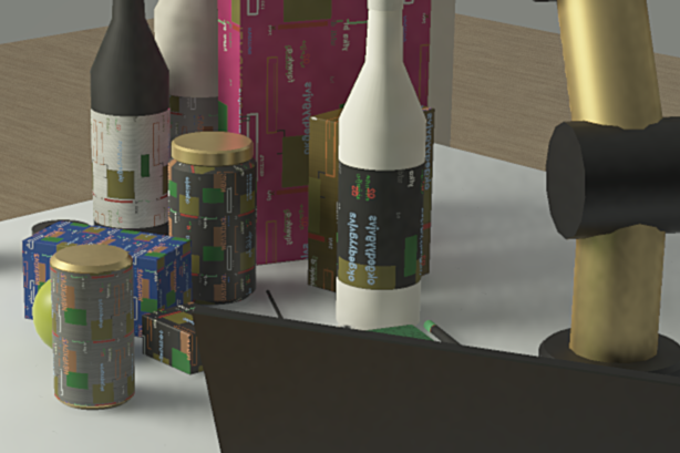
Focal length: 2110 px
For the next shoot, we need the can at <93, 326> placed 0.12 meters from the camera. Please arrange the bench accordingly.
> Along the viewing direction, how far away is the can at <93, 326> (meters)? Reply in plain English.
It's 1.67 meters away.
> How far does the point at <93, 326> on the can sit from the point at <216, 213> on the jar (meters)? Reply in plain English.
Somewhere around 0.28 meters.
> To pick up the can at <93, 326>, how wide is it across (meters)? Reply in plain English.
Somewhere near 0.06 meters.
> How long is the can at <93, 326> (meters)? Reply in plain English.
I make the can at <93, 326> about 0.13 meters.
